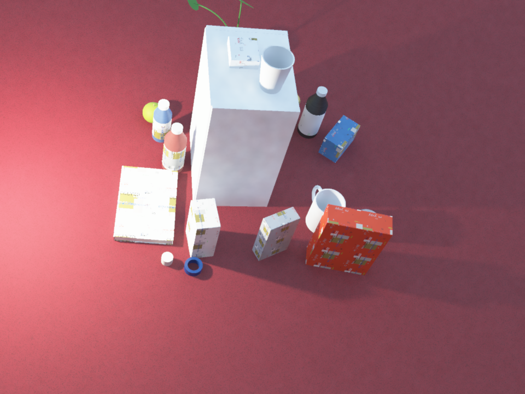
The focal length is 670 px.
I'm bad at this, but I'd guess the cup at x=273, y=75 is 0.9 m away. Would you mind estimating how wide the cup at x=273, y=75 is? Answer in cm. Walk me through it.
Distance ≈ 150.1 cm
Opposite edges: (261, 68), (290, 70)
Size in pixels = sqrt((290 - 261)^2 + (70 - 68)^2) = 29 px
True size = distance * size in pixels / focal length = 150.1 * 29 / 670 = 6.5 cm
